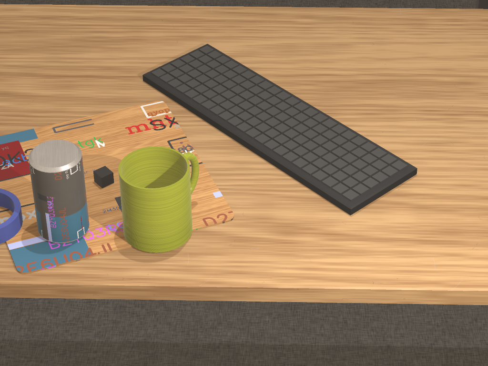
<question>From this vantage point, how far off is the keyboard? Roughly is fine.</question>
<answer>1.8m</answer>
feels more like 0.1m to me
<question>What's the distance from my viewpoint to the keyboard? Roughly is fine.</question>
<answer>1.8m</answer>
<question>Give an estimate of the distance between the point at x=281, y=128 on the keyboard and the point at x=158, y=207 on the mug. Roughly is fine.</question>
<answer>0.3m</answer>
